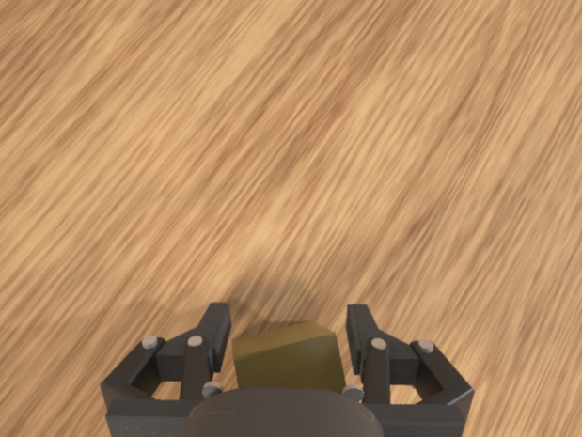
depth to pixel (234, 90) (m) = 0.173
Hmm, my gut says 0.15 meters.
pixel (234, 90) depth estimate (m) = 0.173
